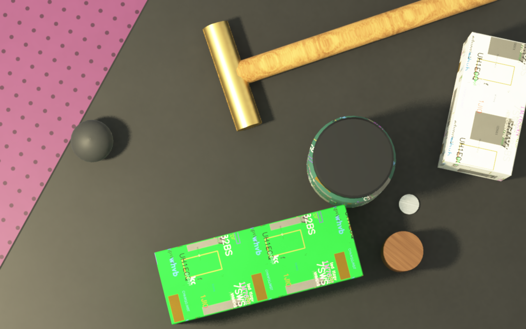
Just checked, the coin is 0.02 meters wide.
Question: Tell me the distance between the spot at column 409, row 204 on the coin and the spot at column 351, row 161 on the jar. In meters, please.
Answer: approx. 0.12 meters

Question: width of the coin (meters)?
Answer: 0.02 meters

